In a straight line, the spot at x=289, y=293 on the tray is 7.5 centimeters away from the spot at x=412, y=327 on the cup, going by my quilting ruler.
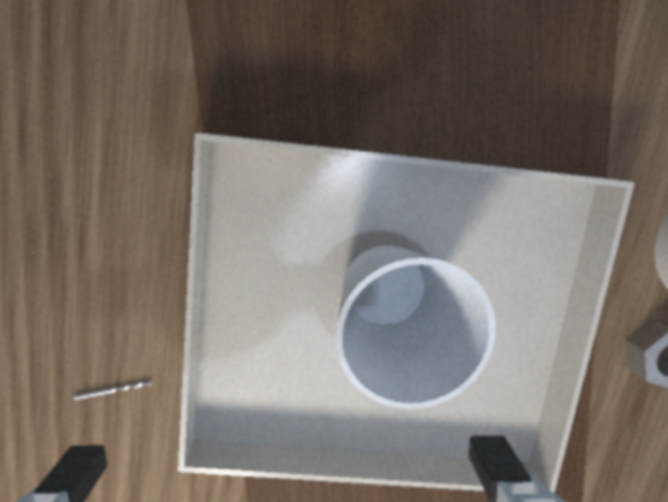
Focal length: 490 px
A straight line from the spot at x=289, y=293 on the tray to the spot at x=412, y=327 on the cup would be 7.5 centimeters long.
